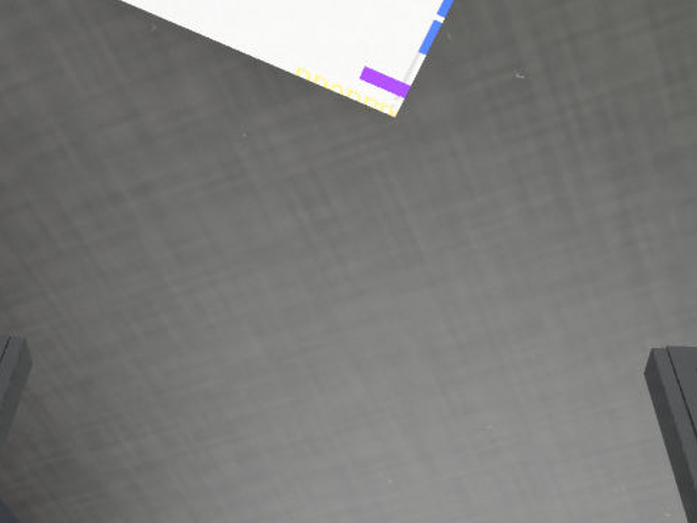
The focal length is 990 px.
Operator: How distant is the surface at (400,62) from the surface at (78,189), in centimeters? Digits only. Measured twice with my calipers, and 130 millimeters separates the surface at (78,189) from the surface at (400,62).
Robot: 13
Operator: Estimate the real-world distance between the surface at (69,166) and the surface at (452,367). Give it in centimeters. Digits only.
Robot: 16.6
